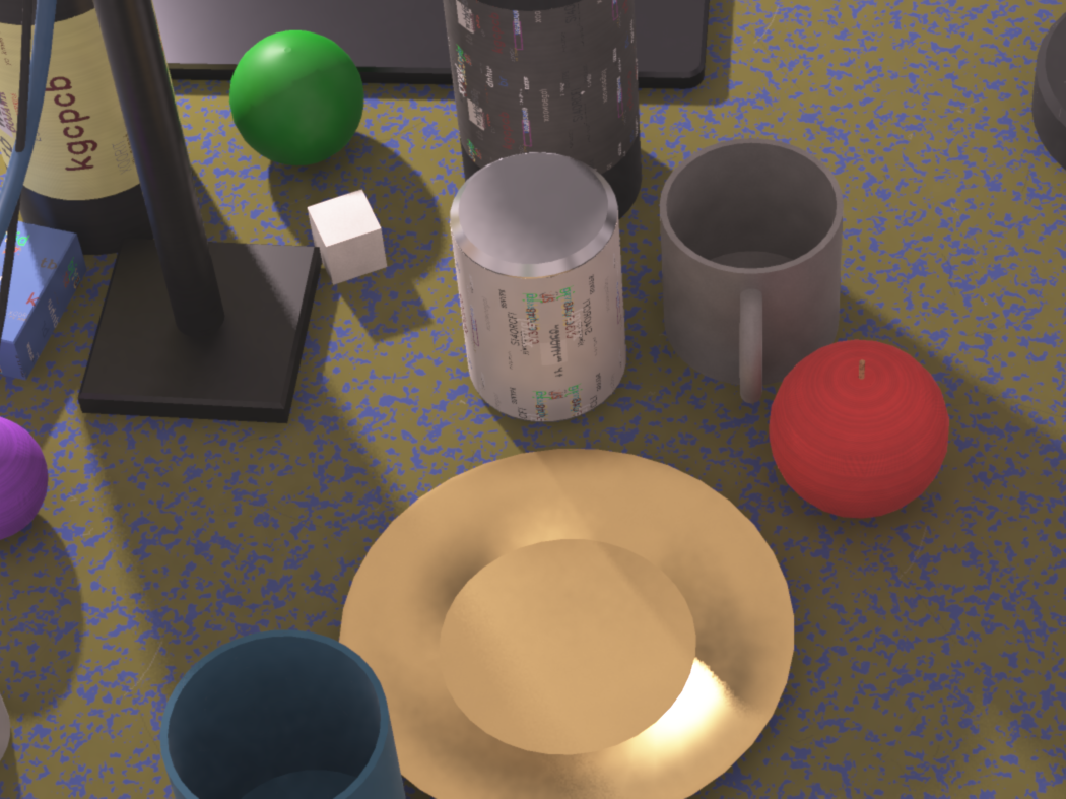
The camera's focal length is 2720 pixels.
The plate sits 118 cm from the camera.
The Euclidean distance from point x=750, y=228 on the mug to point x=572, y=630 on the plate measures 23 cm.
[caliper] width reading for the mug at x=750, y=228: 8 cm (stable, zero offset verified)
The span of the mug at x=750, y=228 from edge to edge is 8 cm.
